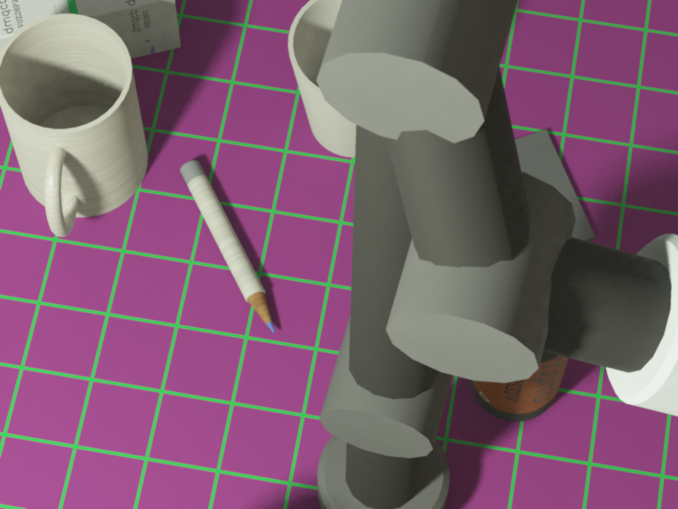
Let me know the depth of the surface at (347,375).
about 97.3 cm
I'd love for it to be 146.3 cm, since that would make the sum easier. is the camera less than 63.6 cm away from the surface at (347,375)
no
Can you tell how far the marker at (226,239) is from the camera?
about 122.6 cm
